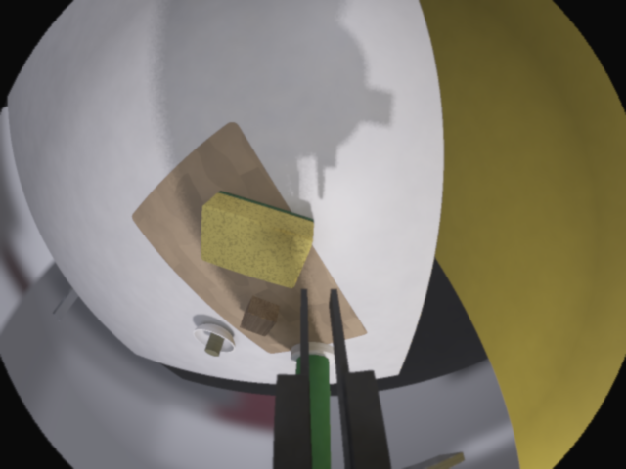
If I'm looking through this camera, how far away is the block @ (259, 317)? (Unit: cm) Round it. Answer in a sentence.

That's 26 cm.

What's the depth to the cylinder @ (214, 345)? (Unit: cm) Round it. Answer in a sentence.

The depth is 32 cm.

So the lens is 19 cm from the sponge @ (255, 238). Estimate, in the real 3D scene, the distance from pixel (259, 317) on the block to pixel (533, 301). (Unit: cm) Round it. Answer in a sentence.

I get 59 cm.

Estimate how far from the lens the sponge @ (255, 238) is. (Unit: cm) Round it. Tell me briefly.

From what you told me, 19 cm.

